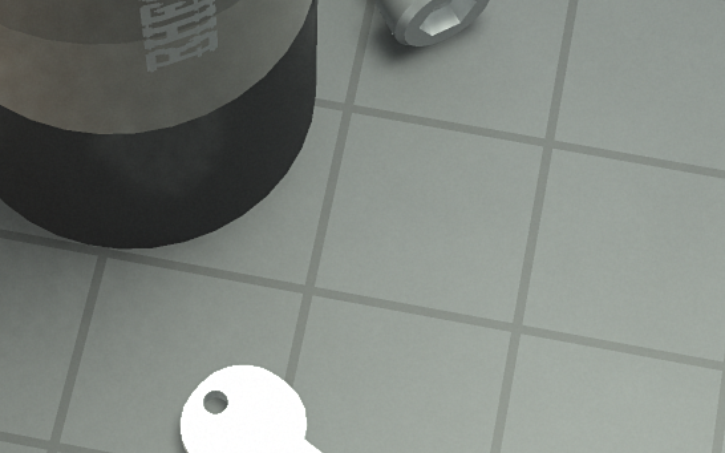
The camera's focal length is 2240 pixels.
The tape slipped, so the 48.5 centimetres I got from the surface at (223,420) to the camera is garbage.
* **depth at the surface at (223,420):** 34.4 centimetres
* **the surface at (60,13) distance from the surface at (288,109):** 6.2 centimetres
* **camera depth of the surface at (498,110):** 37.2 centimetres
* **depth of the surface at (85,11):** 29.2 centimetres
